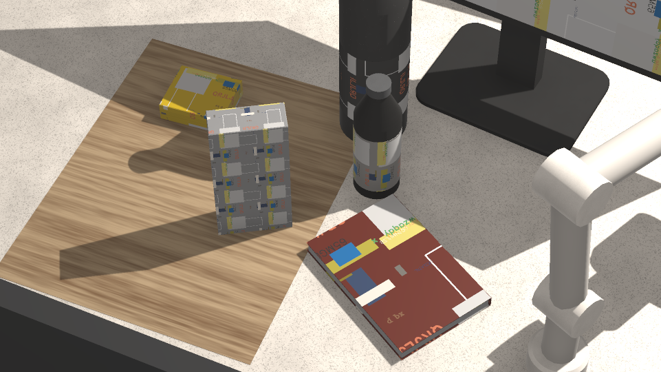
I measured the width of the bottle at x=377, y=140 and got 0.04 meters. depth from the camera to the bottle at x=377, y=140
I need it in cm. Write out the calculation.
Real size: about 4.0 cm (your figure)
Opposite edges: (353, 135), (401, 136)
Size in the image = sqrt((401 - 353)^2 + (136 - 135)^2) = 48 px
Focal length: about 1470 px
Distance = focal length * real size / size in the image = 1470 * 4.0 / 48 = 122.5 cm
